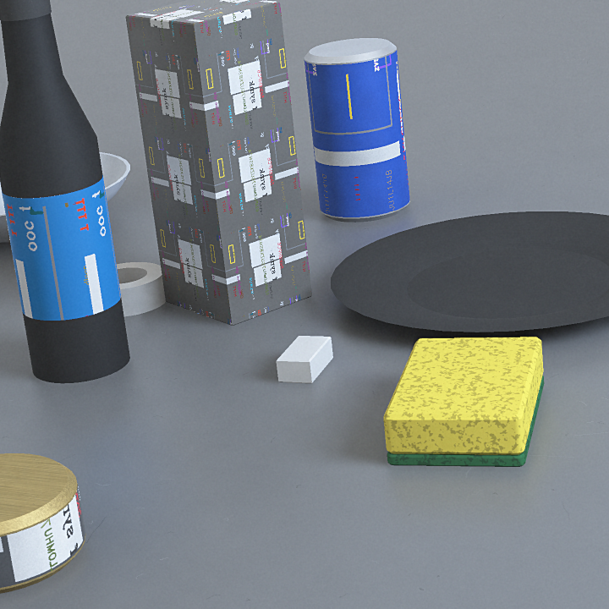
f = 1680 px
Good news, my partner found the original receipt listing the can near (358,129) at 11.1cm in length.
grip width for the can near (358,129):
5.4cm.
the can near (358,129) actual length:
11.1cm.
